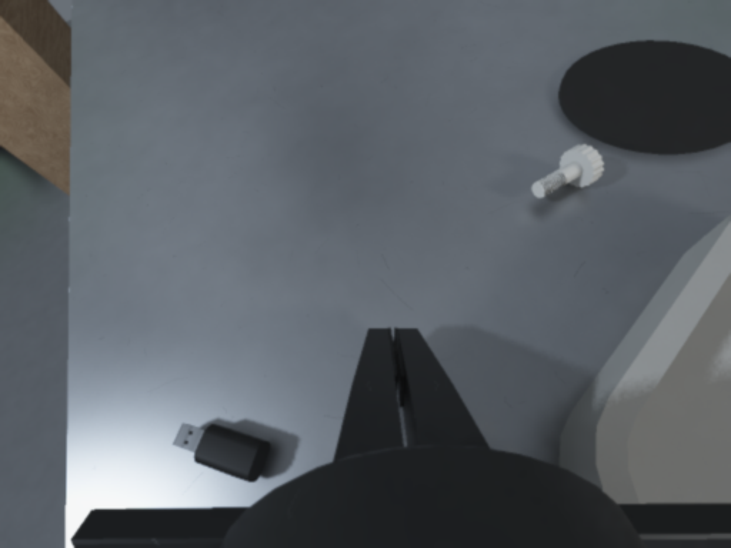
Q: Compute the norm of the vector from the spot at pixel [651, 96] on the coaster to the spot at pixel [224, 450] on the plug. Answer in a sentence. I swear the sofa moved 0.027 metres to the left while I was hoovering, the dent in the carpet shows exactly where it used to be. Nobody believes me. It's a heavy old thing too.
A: I get 0.269 metres.
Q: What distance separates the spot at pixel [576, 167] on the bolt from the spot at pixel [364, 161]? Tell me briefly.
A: approx 0.11 metres
